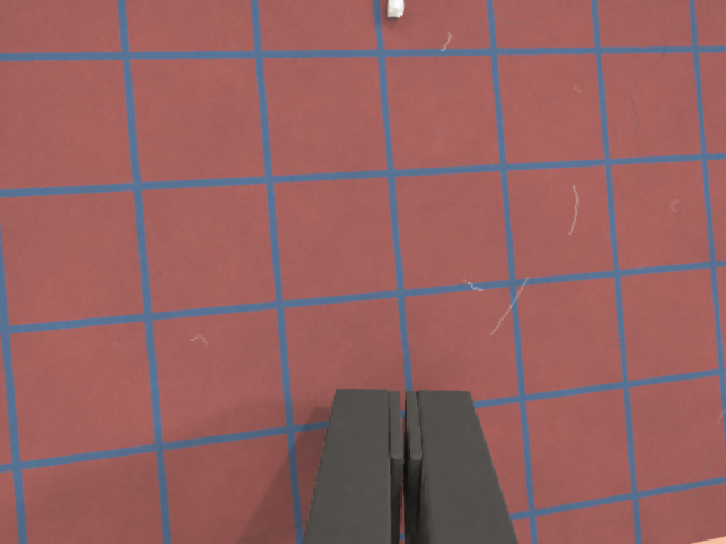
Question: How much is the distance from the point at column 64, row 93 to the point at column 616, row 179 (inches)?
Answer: 4.4

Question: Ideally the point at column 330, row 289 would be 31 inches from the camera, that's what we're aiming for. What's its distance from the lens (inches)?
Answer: 4.8

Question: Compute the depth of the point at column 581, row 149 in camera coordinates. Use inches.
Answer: 5.3

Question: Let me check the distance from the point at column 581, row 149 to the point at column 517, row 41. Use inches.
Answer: 1

